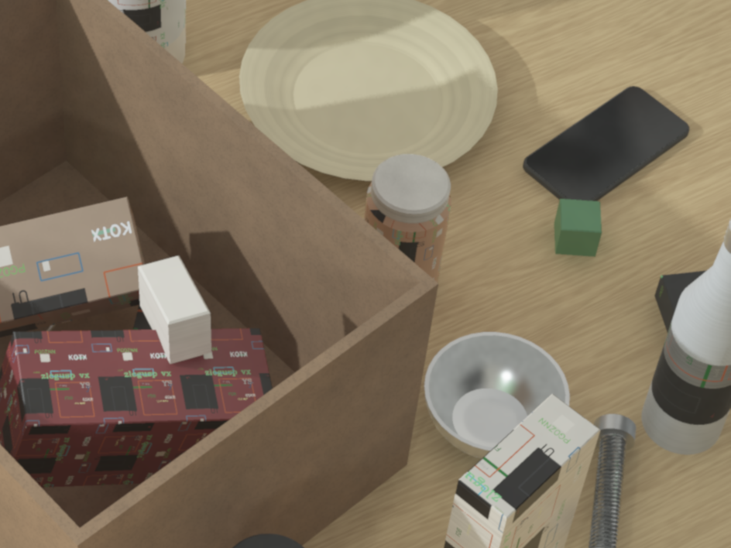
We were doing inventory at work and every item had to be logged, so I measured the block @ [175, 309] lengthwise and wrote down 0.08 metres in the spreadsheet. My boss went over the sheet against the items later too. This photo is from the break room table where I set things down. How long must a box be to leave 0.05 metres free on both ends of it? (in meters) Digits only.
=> 0.18
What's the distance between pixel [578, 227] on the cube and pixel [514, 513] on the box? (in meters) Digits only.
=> 0.44
